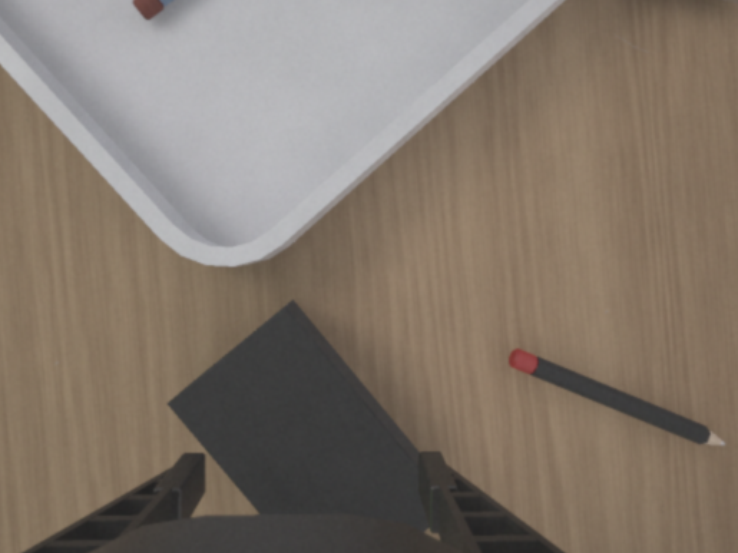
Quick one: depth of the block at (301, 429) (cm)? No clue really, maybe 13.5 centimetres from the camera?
That's 17.2 centimetres.
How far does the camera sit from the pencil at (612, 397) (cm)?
Looks like 19.8 centimetres.
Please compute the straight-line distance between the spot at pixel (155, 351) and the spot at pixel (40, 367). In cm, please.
~4.3 centimetres
